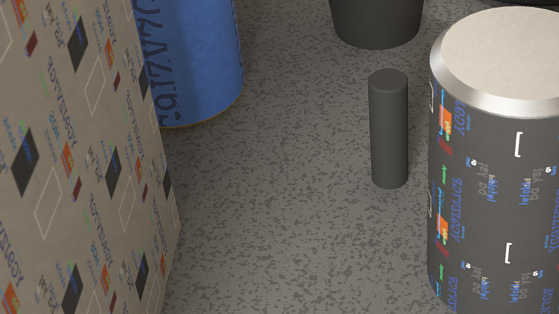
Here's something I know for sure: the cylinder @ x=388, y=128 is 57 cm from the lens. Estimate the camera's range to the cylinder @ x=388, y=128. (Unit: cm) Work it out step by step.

Depth = 57.0 cm (given)
Answer: 57.0 cm
